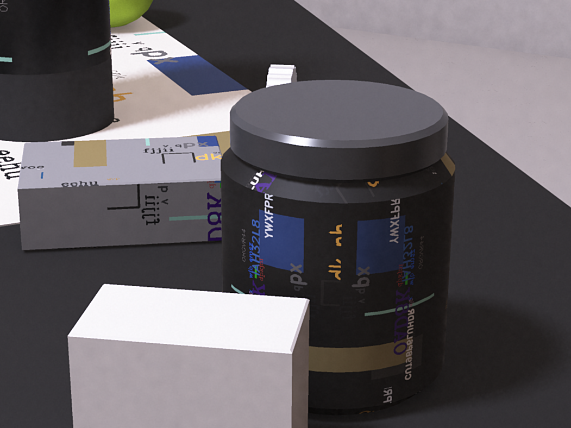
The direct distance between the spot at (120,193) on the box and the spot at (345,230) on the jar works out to 0.189 meters.
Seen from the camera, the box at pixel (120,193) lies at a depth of 0.587 meters.
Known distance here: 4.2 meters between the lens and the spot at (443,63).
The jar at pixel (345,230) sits 0.421 meters from the camera.
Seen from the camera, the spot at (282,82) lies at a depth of 0.698 meters.
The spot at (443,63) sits 4.2 meters from the camera.
